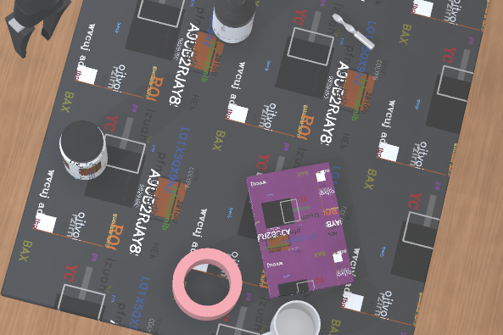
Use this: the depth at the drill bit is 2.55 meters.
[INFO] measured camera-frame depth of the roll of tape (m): 2.44
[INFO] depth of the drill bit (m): 2.55
